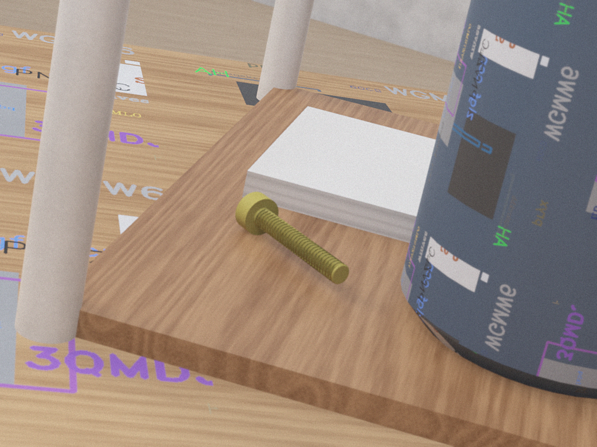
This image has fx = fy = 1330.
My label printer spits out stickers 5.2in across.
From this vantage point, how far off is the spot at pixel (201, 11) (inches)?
139.8in.
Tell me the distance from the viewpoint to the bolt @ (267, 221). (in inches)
14.8in.
